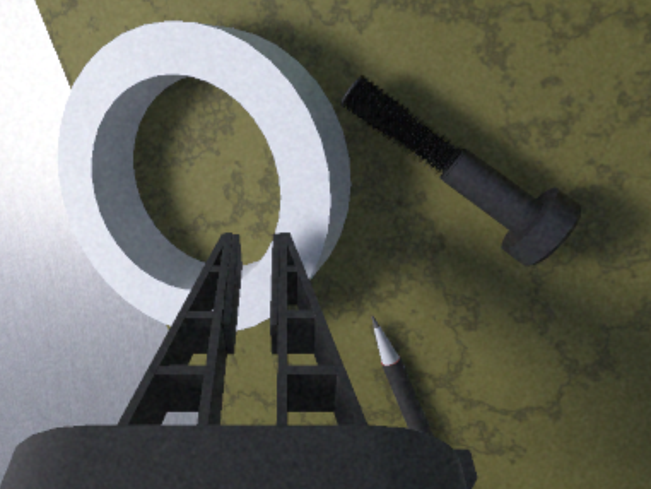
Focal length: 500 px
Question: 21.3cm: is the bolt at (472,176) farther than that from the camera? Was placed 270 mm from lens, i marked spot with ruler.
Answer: Yep

